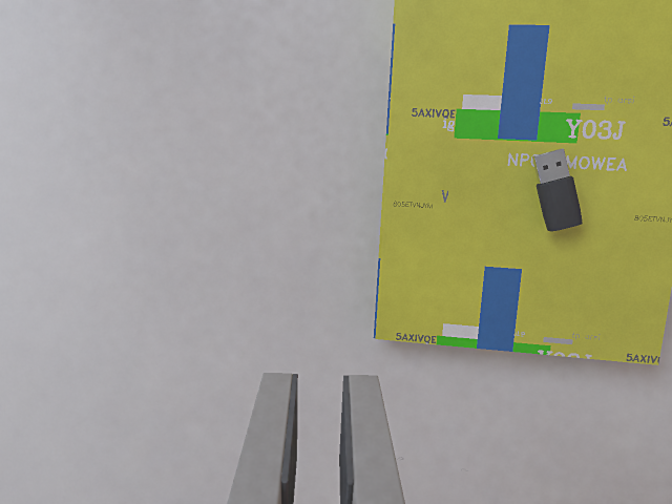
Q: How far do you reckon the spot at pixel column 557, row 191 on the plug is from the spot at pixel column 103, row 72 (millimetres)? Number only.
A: 221
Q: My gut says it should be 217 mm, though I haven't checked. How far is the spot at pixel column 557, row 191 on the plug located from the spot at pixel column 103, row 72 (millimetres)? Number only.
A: 221
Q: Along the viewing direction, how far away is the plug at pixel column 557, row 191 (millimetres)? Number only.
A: 218
